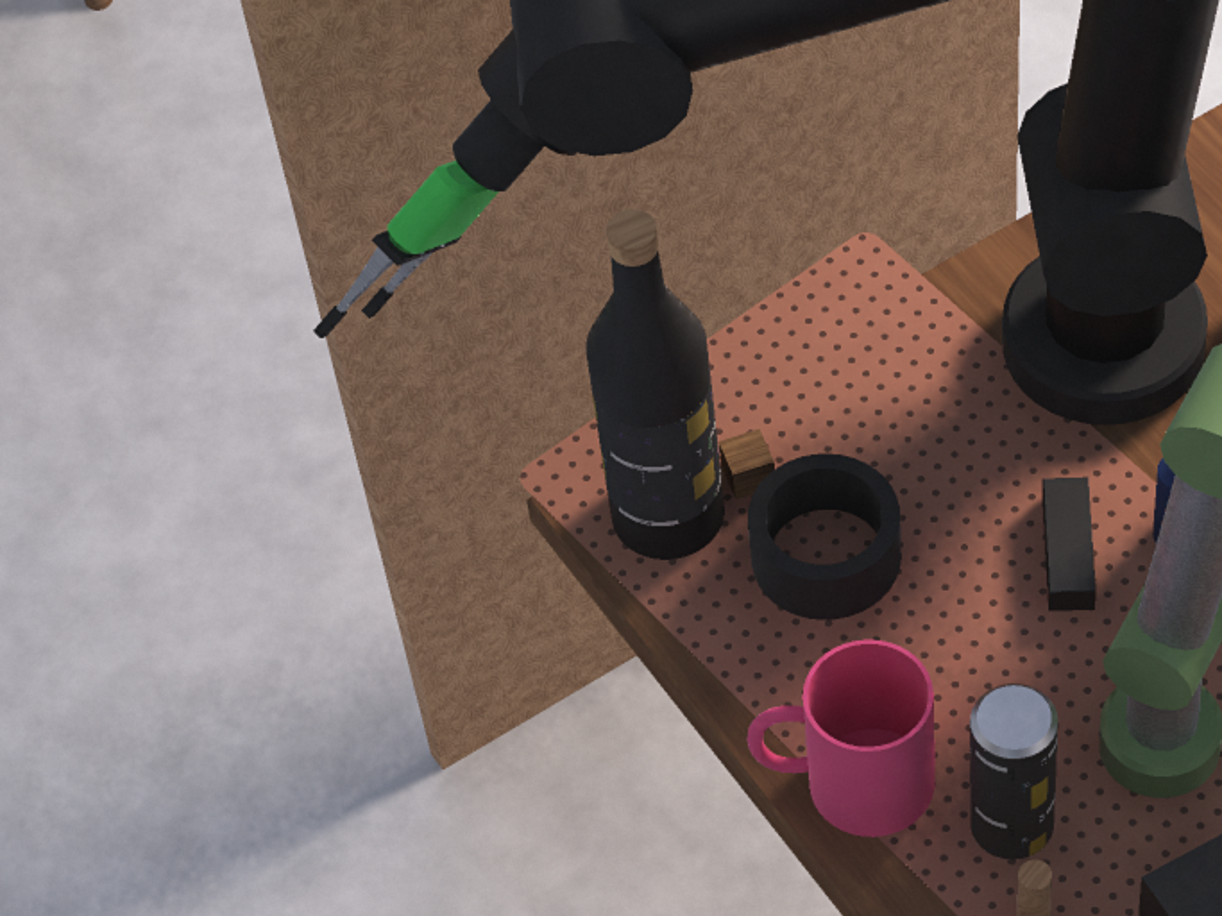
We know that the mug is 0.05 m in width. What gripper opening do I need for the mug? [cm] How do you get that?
Real span = 5.0 cm (given)
There's nothing to calculate: the width is 5.0 cm.
